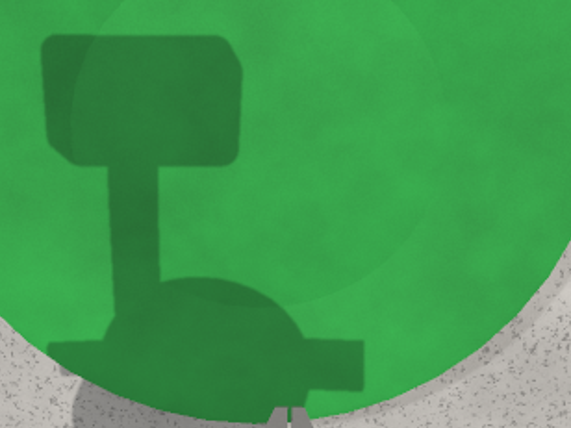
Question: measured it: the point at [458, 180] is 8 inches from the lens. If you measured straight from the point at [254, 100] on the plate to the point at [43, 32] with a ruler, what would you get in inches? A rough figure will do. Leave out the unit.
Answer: 2

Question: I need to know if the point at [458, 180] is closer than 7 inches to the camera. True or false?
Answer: False

